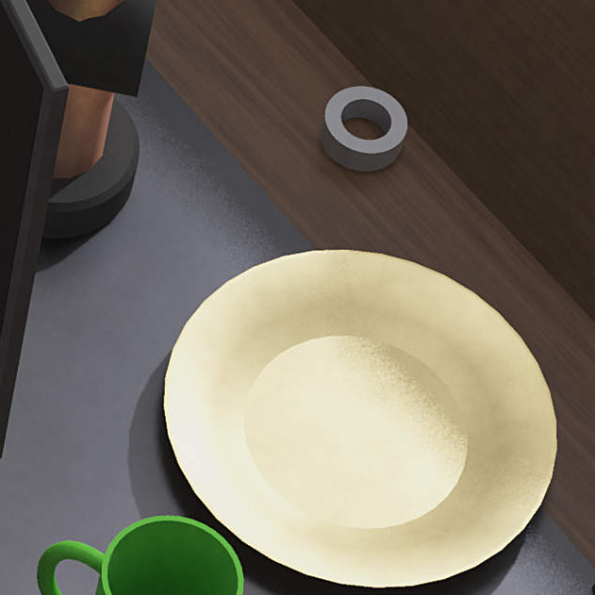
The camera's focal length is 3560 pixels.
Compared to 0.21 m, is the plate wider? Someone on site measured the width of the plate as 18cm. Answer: nope
